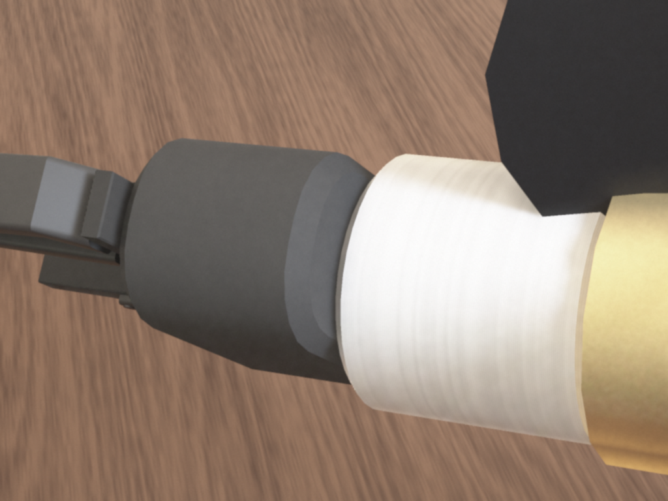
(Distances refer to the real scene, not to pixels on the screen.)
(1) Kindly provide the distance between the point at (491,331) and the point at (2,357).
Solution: About 458 millimeters.
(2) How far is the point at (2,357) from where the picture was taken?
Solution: 830 millimeters or so.
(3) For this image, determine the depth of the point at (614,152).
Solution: The camera is 409 millimeters from the point at (614,152).
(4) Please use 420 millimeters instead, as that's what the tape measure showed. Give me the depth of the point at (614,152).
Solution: You said it's 420 millimeters.
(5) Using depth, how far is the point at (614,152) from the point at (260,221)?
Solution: Straight line: 92 millimeters.
